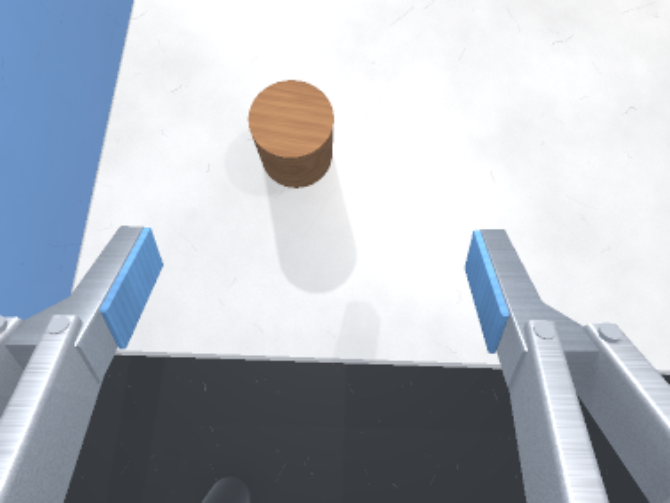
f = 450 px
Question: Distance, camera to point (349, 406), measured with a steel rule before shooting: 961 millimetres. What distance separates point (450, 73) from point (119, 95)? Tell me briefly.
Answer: 163 millimetres

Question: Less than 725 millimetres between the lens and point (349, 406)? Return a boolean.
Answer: False

